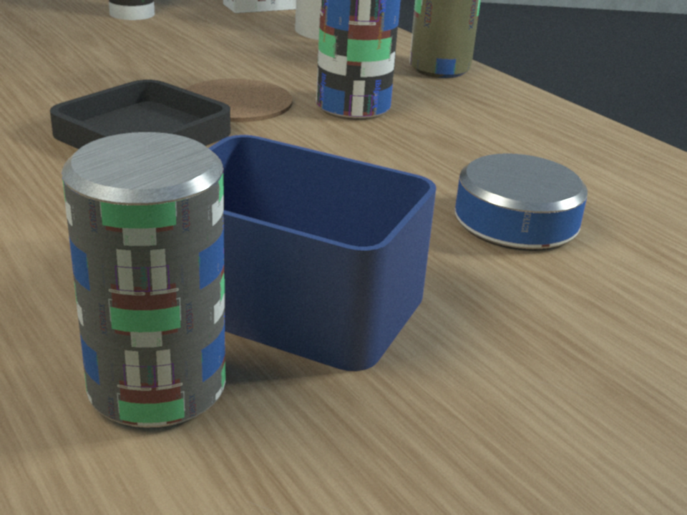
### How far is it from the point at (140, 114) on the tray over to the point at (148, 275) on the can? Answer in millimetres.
Approximately 400 millimetres

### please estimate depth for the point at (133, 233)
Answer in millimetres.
Approximately 348 millimetres

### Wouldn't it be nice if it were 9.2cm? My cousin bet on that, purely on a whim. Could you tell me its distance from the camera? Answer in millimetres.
Approximately 348 millimetres

